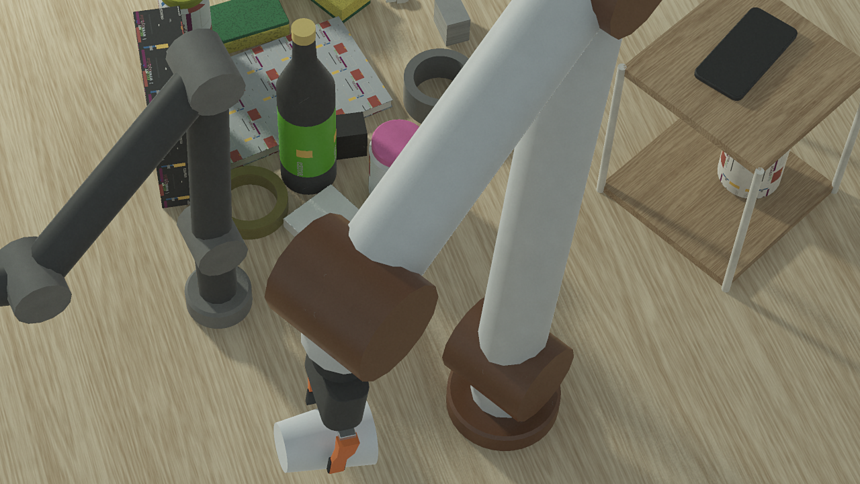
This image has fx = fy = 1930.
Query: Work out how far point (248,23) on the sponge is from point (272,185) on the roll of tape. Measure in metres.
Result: 0.28 metres
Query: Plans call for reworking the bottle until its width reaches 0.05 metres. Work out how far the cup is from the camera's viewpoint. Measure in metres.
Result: 1.98 metres
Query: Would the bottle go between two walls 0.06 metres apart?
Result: no
